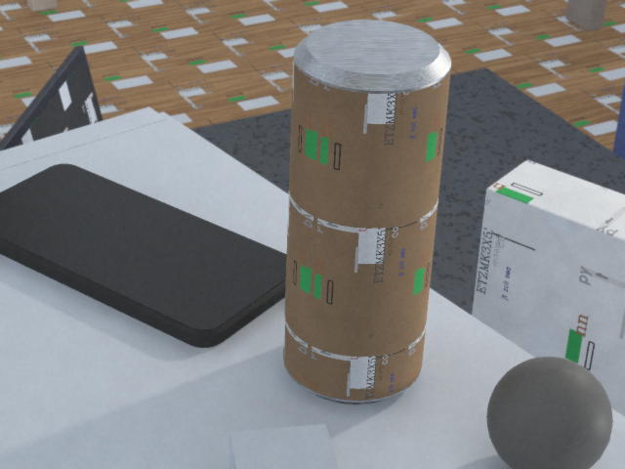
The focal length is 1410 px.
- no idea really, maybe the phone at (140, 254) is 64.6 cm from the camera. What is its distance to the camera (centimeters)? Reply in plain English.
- The phone at (140, 254) sits 58.9 cm from the camera.
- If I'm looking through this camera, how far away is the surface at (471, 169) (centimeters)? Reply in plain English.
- The depth of the surface at (471, 169) is 155.2 cm.
